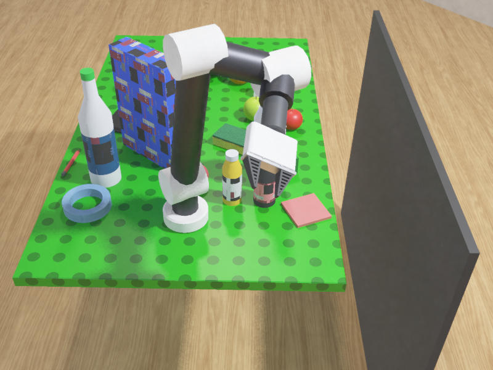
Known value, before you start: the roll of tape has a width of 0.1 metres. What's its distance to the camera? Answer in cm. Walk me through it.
Real span ≈ 10.0 cm (as stated)
Endpoints: (63, 209), (110, 197)
Span in pixels = √((110 − 63)² + (209 − 197)²) = 49 px
Focal length ≈ 570 px
Distance from the camera = focal length × real span / span in pixels = 570 × 10.0 / 49 = 116.3 cm
